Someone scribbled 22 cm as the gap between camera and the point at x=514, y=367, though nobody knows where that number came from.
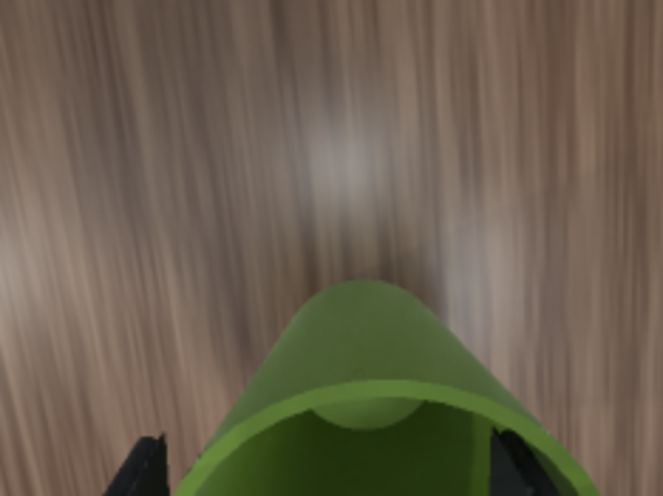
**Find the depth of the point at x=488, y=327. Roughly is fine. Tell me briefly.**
19 cm or so.

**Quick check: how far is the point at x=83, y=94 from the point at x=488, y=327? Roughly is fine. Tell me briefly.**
16 cm

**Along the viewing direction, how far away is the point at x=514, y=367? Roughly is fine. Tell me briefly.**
20 cm from the camera.

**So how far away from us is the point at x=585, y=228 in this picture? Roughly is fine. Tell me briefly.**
Close to 19 cm.

